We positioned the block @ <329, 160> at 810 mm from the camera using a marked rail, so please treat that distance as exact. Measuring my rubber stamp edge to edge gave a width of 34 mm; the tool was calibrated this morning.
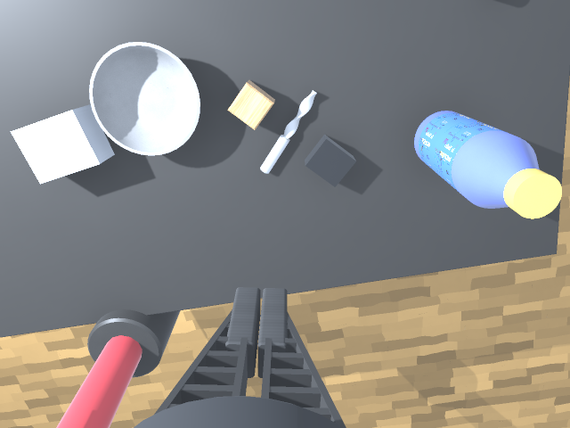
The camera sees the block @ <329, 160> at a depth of 810 mm.
